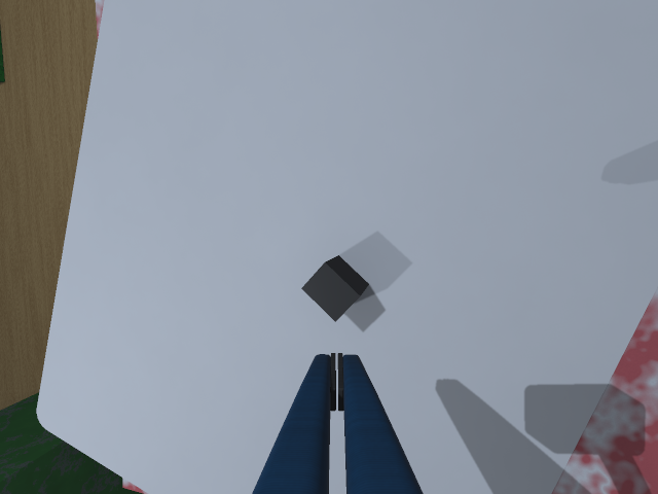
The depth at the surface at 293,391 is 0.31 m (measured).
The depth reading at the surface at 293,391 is 0.31 m.
